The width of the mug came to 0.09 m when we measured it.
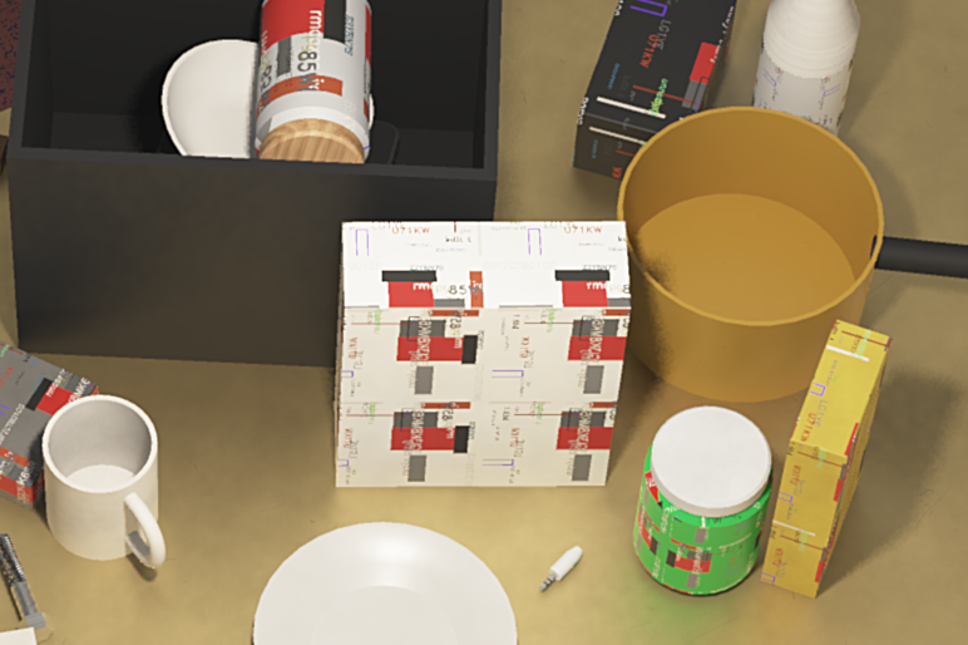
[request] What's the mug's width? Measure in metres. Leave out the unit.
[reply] 0.09
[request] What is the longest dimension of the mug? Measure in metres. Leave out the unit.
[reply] 0.14
